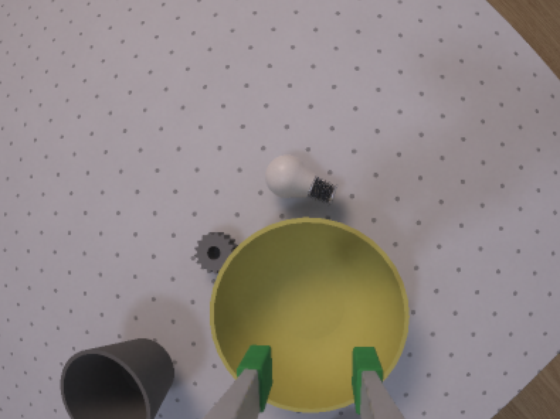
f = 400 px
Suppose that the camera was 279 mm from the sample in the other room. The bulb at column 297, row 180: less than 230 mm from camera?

no

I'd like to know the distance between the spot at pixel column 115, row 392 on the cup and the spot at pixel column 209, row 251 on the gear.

143 mm

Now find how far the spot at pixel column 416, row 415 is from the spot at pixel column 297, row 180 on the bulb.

208 mm

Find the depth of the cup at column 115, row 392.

285 mm

